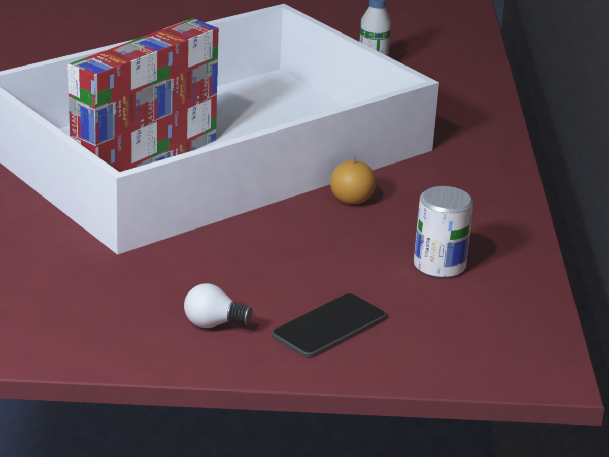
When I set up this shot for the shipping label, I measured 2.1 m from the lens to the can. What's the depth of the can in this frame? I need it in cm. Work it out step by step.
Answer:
Depth ≈ 210.0 cm (from the question)
Answer: 210.0 cm
